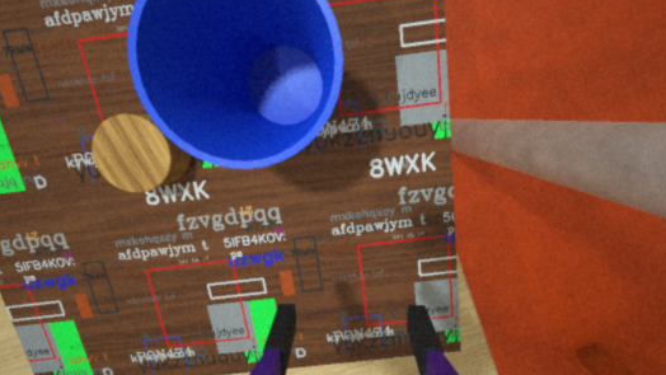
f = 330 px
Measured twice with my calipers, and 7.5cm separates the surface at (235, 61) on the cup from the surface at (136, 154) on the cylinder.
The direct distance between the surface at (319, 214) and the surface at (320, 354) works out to 10.6cm.
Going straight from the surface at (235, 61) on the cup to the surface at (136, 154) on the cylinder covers 7.5cm.
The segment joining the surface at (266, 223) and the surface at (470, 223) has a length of 87.7cm.
